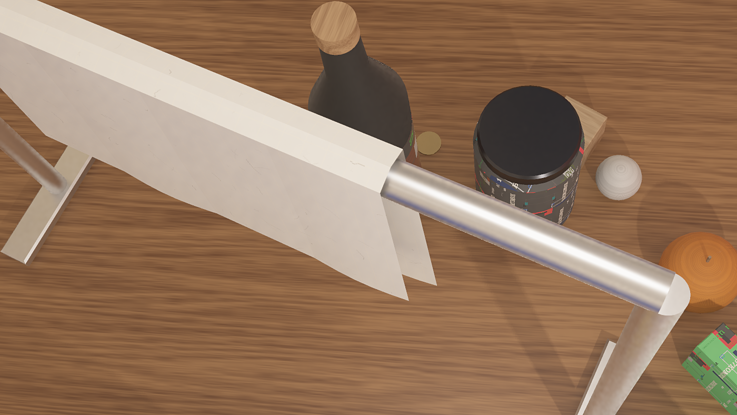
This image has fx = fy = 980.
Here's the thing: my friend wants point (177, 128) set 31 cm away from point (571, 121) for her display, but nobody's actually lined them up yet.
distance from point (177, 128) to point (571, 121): 36.3 cm.
